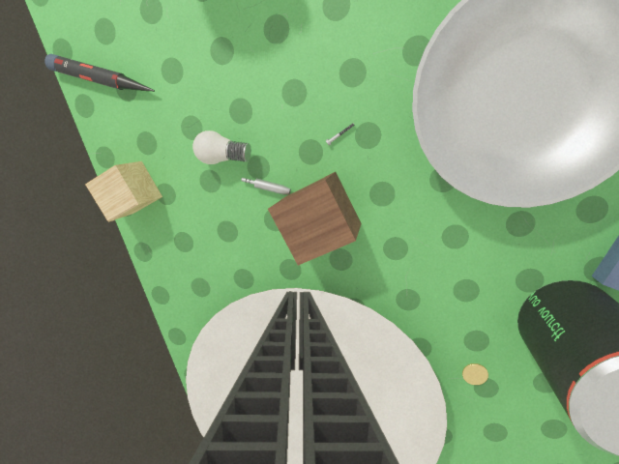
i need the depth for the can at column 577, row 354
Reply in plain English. About 23 cm.
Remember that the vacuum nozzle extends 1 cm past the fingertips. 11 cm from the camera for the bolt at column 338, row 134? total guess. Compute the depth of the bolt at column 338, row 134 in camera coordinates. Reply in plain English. Approximately 31 cm.
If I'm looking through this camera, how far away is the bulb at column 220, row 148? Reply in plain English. Somewhere near 31 cm.
